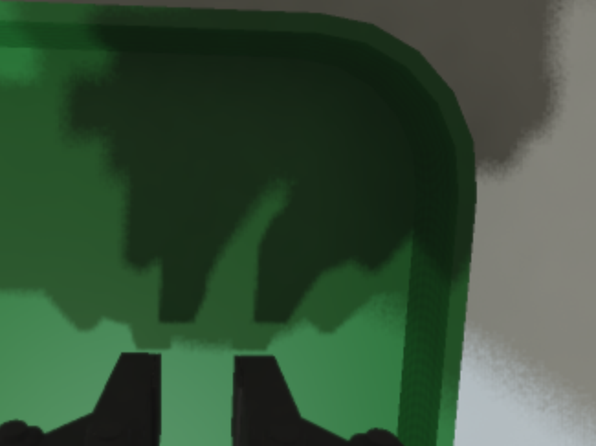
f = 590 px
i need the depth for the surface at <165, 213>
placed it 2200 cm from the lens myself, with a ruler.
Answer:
That 2200 cm doesn't fit this picture. I'd estimate 14.8 cm.
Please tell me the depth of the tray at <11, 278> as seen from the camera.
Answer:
14.1 cm
